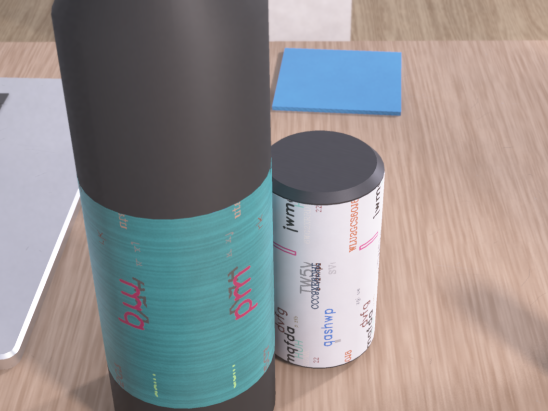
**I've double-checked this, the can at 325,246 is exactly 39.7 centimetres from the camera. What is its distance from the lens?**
39.7 centimetres.

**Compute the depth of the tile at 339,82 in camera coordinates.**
65.4 centimetres.

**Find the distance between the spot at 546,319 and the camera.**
46.7 centimetres.

